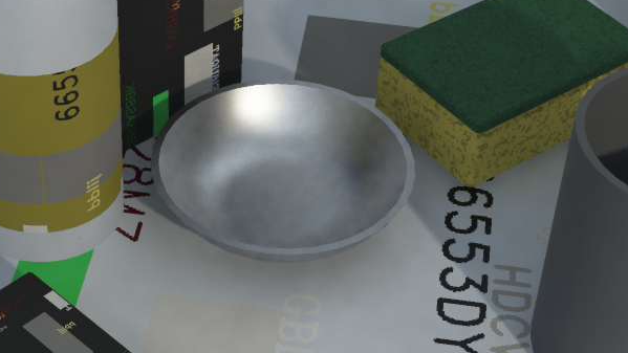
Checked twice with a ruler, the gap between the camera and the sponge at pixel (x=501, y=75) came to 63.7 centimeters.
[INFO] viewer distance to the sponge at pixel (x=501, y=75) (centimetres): 63.7
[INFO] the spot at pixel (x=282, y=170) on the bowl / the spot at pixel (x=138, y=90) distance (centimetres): 6.4
